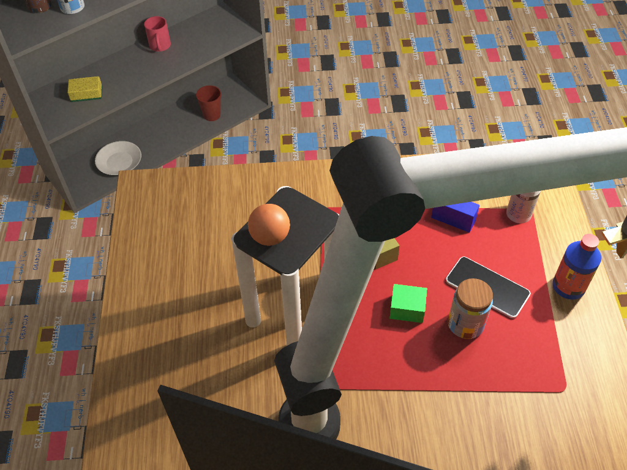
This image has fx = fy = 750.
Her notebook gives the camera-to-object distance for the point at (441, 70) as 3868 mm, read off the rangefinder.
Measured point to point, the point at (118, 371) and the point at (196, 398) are 812 mm apart.
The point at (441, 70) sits 3868 mm from the camera.
